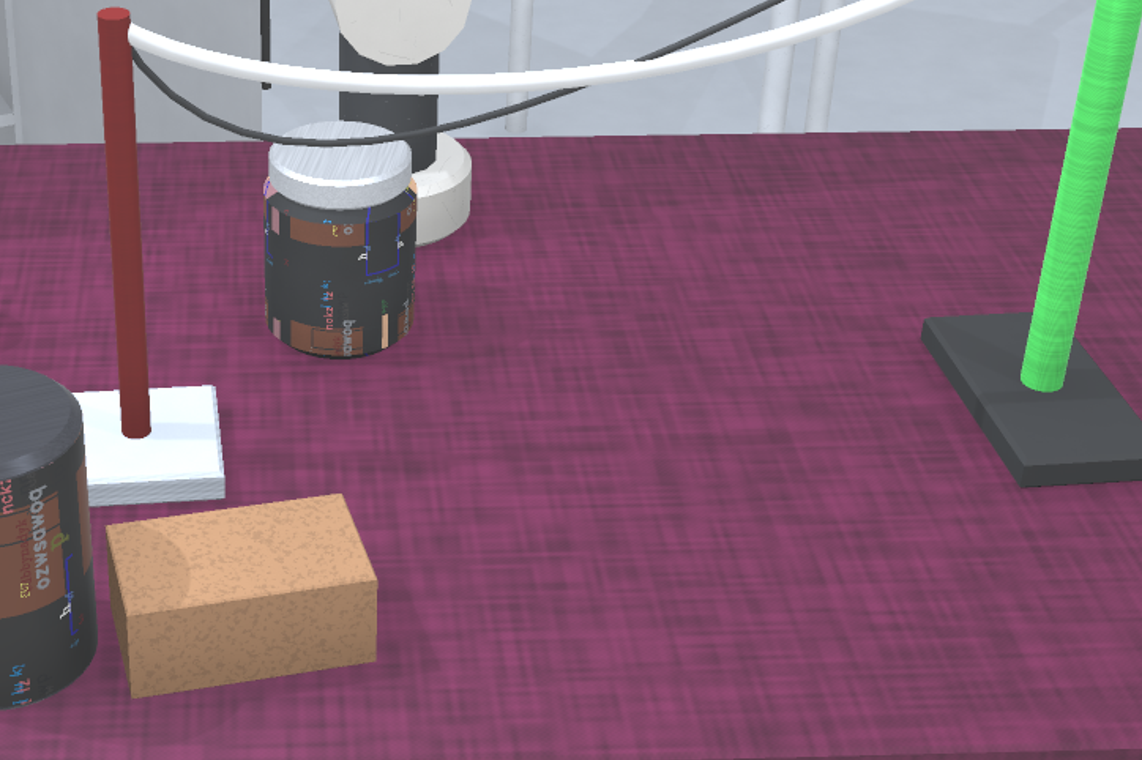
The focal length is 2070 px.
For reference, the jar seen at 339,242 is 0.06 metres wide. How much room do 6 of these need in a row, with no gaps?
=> 0.36 metres
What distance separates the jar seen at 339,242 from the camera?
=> about 0.8 metres
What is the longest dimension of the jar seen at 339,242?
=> about 0.09 metres
